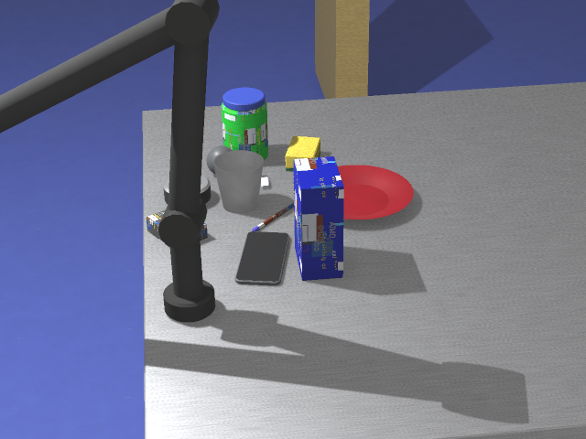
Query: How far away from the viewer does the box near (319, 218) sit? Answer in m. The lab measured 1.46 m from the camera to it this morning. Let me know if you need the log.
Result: 1.46 m
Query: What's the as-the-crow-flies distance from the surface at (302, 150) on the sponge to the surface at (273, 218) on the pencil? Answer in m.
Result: approx. 0.19 m
